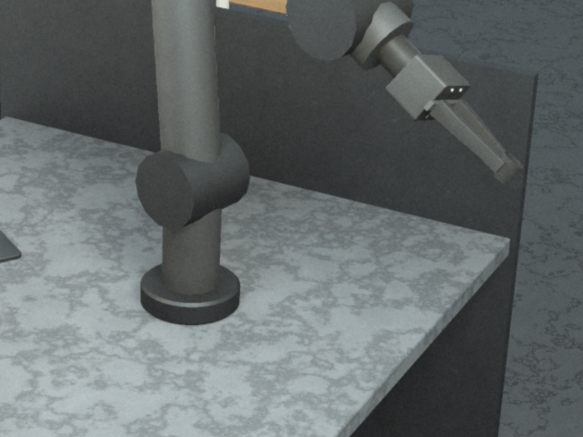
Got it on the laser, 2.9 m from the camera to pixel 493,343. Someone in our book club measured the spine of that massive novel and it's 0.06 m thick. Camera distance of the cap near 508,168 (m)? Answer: 2.13 m
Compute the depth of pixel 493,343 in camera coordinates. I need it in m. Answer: 2.9 m
